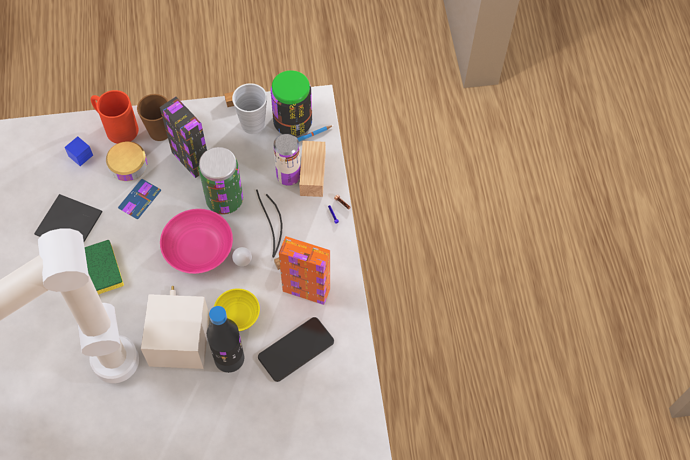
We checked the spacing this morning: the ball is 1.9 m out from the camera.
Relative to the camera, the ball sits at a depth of 1.9 m.
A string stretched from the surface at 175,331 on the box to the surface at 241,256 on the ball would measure 0.2 m.
